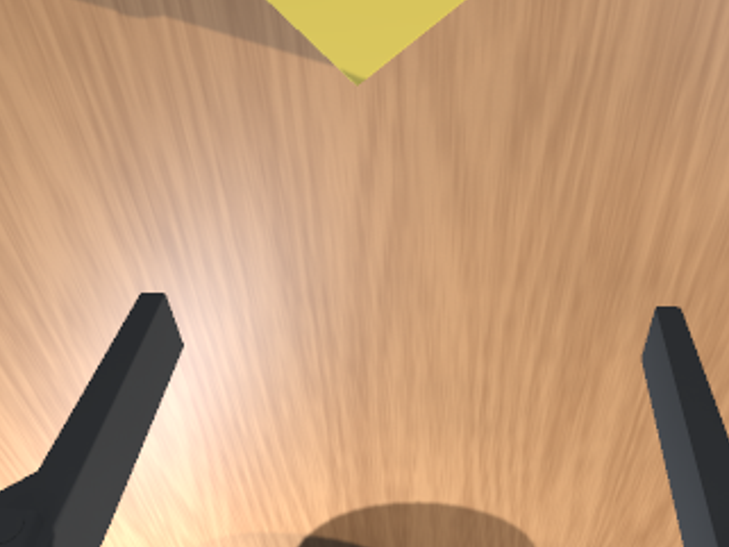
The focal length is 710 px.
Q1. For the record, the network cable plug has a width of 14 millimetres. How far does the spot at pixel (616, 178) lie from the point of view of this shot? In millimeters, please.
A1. Roughly 215 mm.

